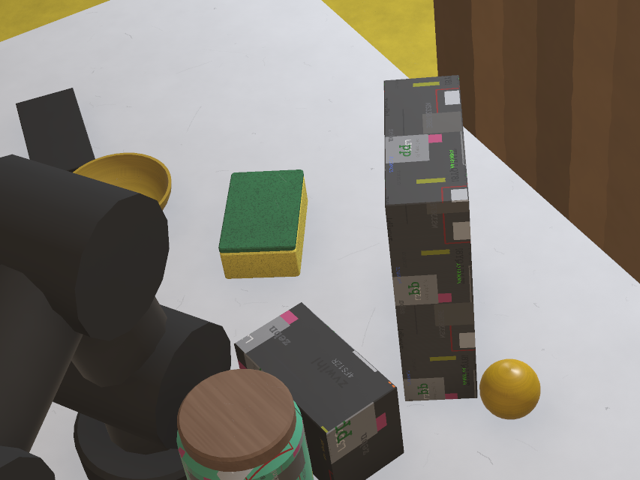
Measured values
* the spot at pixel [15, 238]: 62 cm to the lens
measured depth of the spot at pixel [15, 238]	62 cm.
